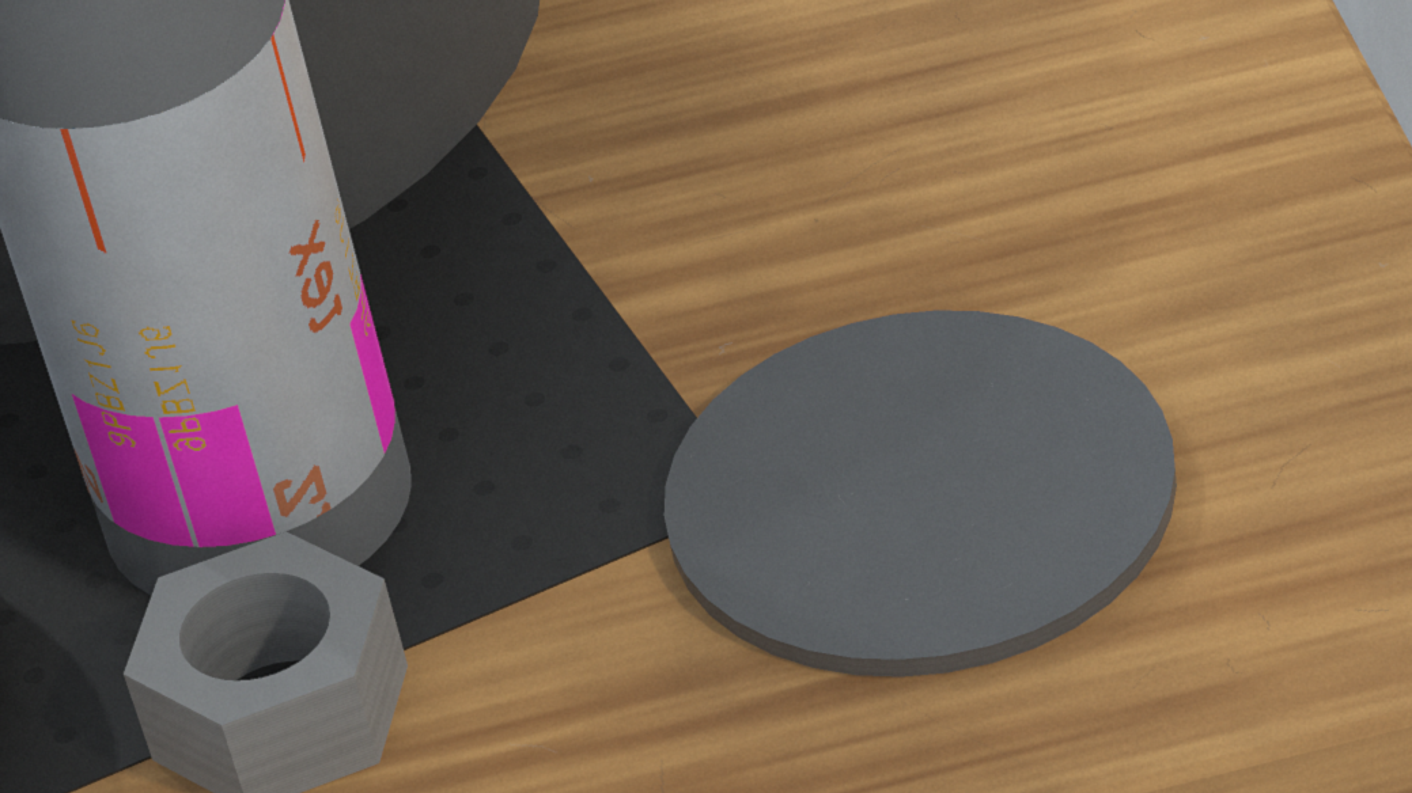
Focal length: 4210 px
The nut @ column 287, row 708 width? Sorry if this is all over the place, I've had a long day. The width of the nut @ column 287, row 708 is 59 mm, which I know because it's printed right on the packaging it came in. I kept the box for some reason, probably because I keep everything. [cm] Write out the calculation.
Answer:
True size = 5.9 cm (from the question)
There's nothing to calculate: the width is 5.9 cm.
